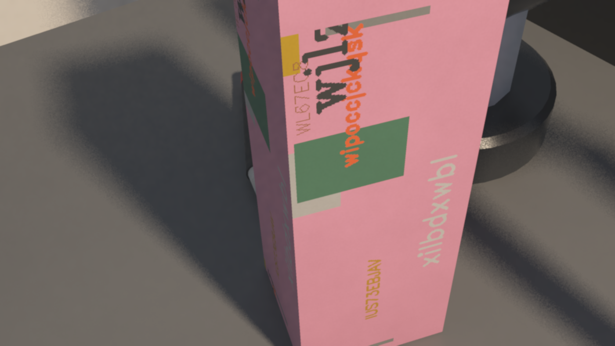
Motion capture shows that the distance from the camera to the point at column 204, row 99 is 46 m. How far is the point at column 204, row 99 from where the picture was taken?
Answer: 46 m can't be right. It looks like about 46.2 cm.
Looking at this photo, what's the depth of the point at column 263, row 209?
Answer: 31.6 cm
